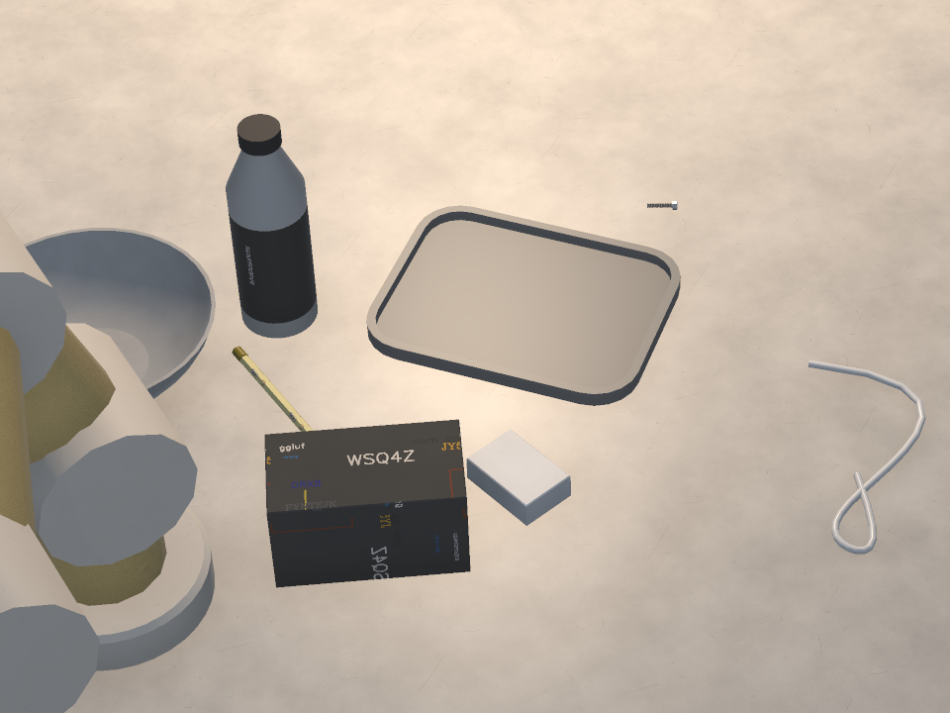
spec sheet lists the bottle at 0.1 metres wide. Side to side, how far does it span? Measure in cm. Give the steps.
True span ~ 10.0 cm (from the question)
No estimate is needed, so the answer is 10.0 cm.
